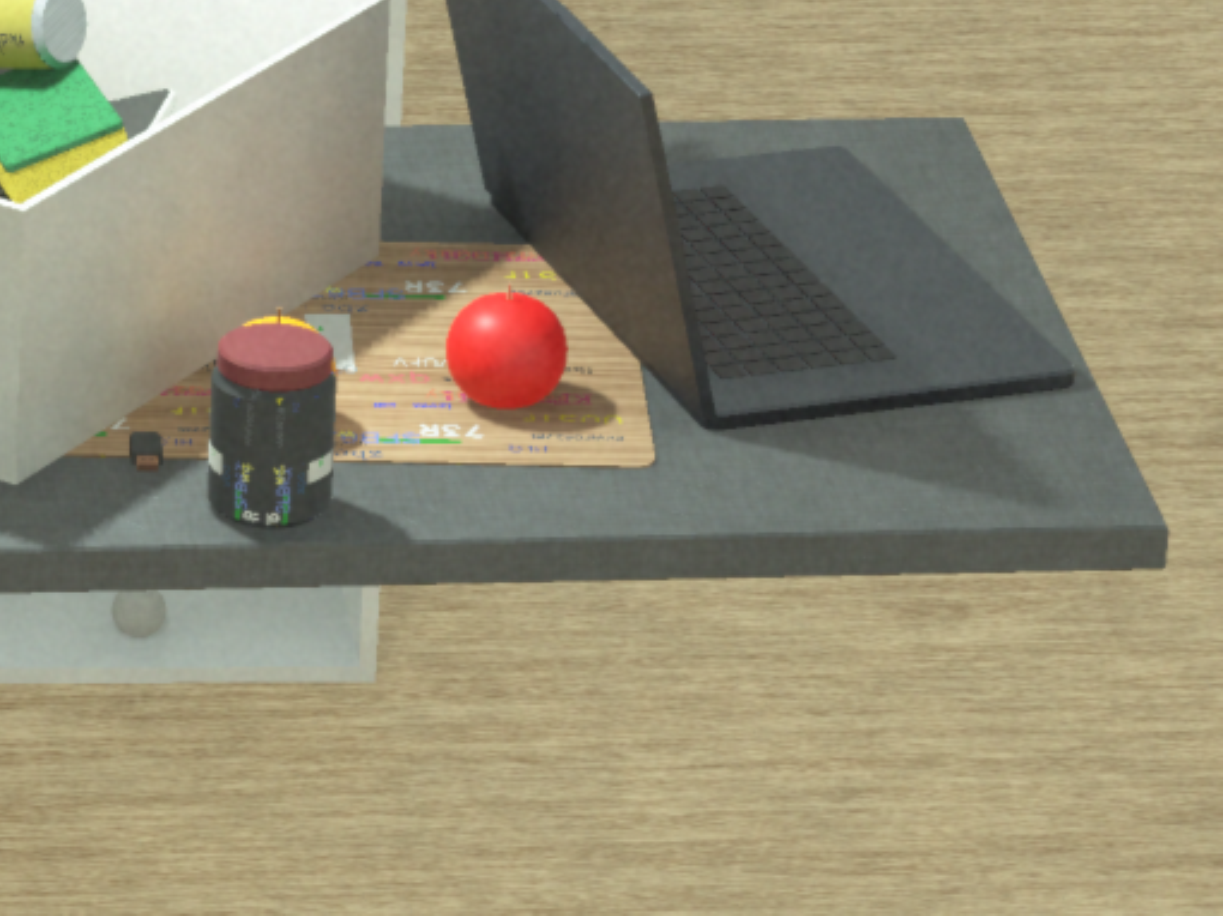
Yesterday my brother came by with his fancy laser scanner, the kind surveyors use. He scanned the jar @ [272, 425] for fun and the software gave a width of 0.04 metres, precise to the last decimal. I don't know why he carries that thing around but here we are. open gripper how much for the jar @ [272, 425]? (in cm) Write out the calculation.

True size ~ 4.0 cm (your figure)
So the width is 4.0 cm.
